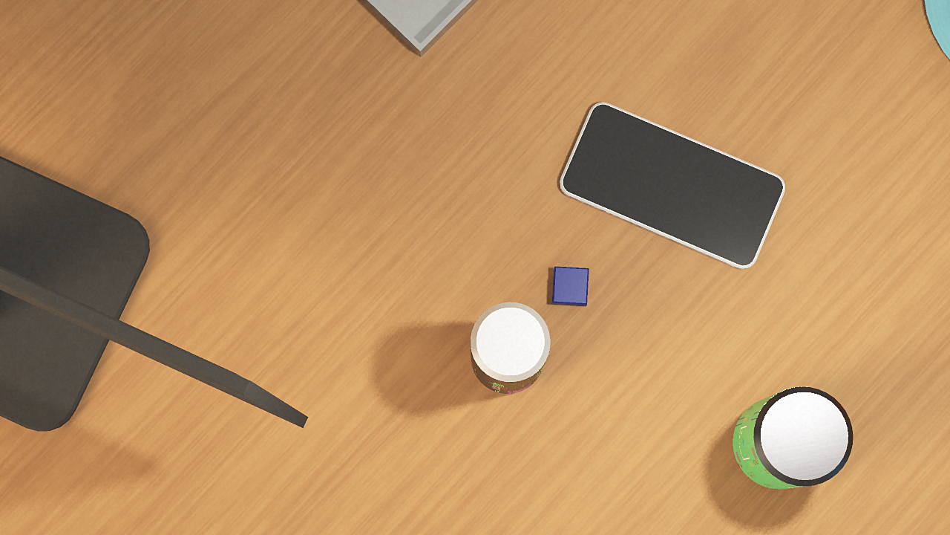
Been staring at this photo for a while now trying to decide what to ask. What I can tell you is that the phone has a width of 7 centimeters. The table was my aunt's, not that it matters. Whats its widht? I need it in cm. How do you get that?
True size ≈ 7.0 cm, as given
So the width is 7.0 cm.
